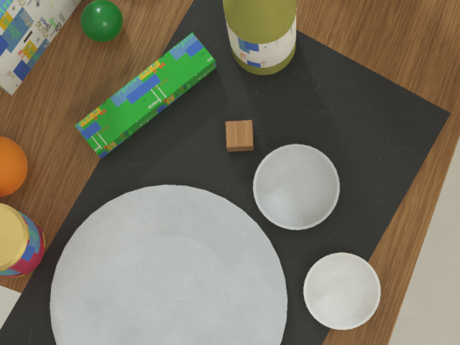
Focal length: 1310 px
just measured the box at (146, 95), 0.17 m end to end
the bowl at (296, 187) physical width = 0.1 m
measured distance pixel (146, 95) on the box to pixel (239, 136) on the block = 0.12 m
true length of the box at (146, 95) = 0.17 m
